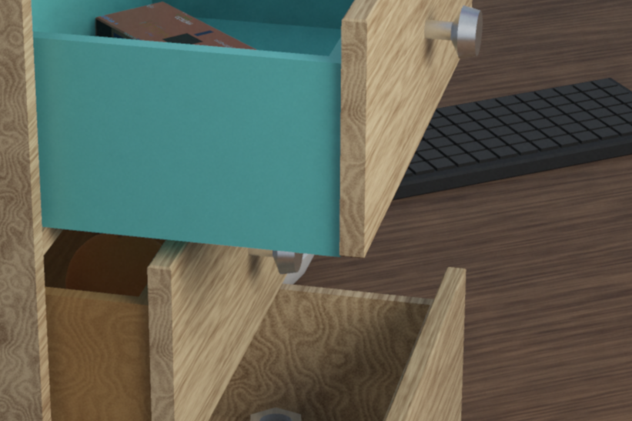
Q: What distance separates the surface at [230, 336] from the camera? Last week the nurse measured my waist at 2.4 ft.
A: approximately 4.3 ft
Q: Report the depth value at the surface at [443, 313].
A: approximately 4.7 ft
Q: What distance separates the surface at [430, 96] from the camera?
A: approximately 4.3 ft
